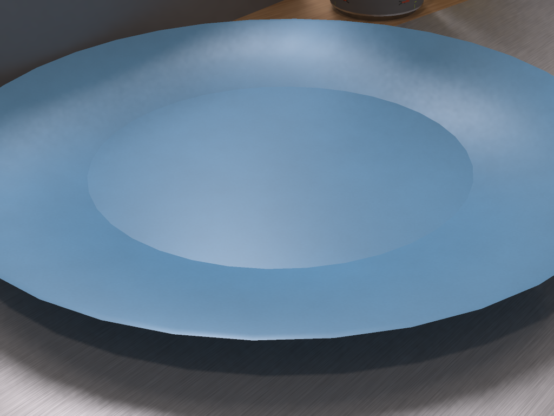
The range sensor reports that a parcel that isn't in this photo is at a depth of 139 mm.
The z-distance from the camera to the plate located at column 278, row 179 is 408 mm.
